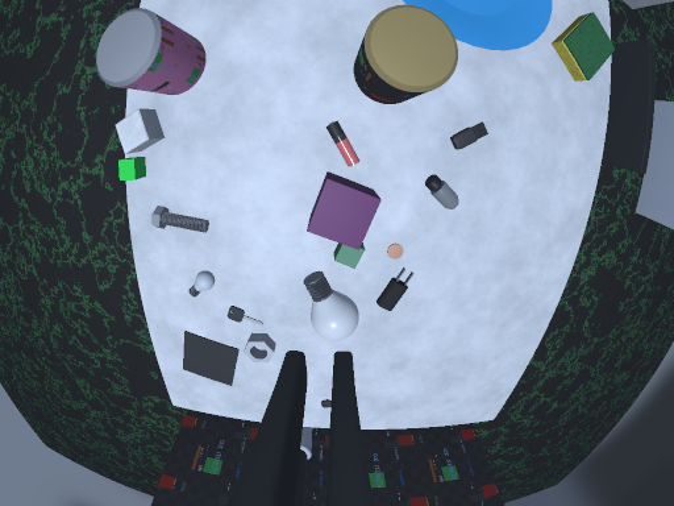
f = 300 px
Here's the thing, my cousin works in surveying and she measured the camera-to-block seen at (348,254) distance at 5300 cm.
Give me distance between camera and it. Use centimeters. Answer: 5300 cm can't be right. It looks like about 33.3 cm.
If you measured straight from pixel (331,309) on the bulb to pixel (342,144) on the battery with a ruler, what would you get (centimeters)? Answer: 17.9 cm
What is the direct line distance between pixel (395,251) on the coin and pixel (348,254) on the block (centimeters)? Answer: 6.4 cm
